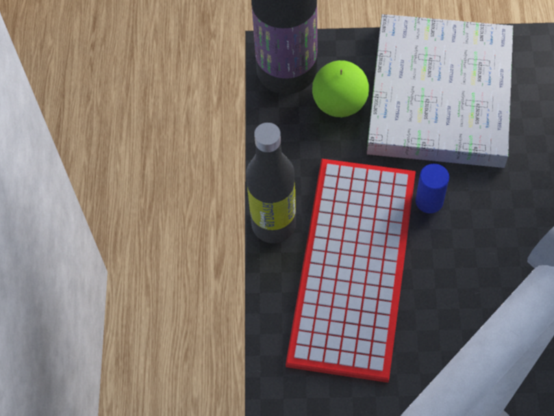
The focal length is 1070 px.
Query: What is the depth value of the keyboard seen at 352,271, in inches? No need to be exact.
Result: 55
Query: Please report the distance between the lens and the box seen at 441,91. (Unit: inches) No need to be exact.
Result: 59
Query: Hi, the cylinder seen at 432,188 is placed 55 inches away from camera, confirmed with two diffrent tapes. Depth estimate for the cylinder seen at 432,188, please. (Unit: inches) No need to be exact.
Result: 55
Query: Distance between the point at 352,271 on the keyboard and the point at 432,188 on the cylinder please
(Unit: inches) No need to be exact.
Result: 6
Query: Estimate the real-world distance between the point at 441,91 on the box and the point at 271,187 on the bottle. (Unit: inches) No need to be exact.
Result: 13
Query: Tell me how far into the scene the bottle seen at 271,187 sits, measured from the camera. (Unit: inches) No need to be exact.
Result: 52
